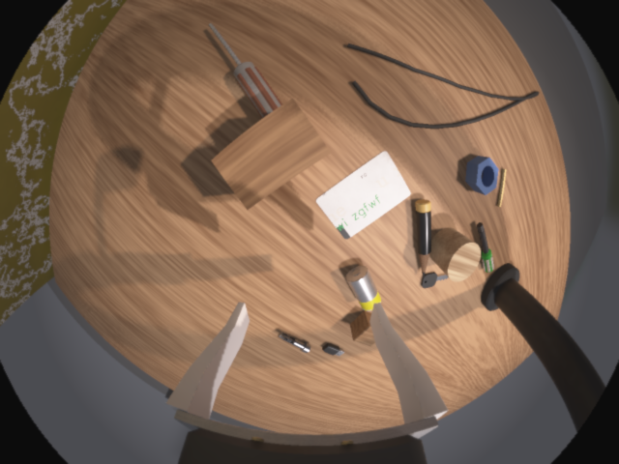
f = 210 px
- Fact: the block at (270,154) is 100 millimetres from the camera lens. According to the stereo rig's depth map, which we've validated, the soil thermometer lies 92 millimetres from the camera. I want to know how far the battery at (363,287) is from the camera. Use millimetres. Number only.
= 172
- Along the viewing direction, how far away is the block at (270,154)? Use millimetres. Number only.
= 100
